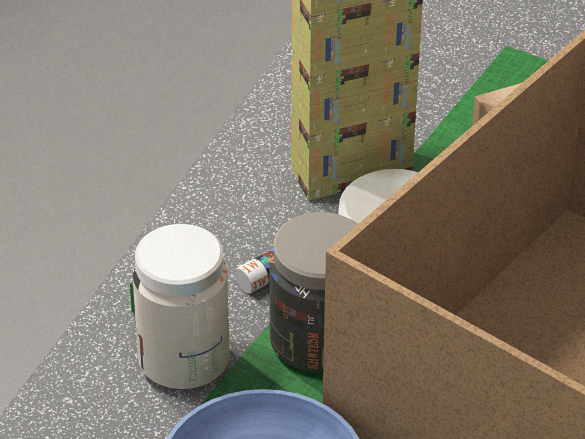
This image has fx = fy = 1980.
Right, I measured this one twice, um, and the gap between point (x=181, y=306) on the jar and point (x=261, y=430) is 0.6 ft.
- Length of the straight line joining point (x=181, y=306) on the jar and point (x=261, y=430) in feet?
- 0.6 ft
